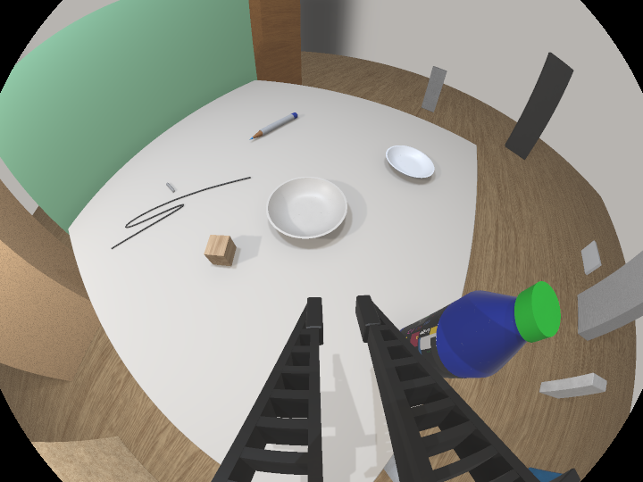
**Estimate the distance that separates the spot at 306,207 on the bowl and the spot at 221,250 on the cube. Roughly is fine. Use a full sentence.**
Going straight from the spot at 306,207 on the bowl to the spot at 221,250 on the cube covers 14 centimeters.

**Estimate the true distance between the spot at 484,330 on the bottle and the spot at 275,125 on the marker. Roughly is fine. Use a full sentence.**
The straight-line distance between the spot at 484,330 on the bottle and the spot at 275,125 on the marker is 50 centimeters.

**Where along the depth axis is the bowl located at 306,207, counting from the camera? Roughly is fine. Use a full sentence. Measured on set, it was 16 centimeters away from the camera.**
The distance from the camera to the bowl located at 306,207 is 16 centimeters.

